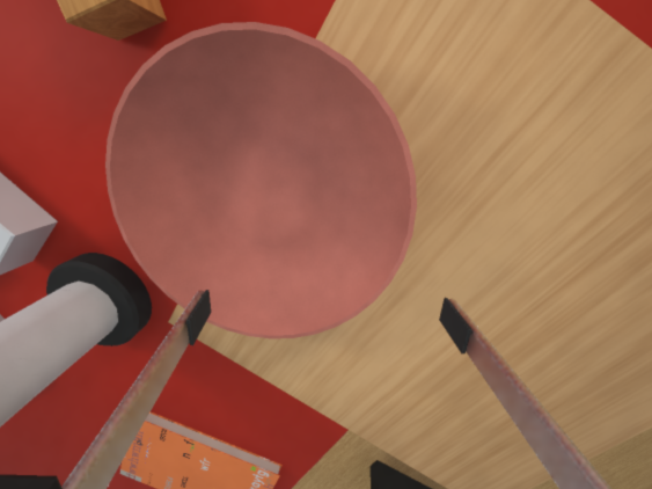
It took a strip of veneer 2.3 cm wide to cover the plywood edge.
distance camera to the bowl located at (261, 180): 19.8 cm
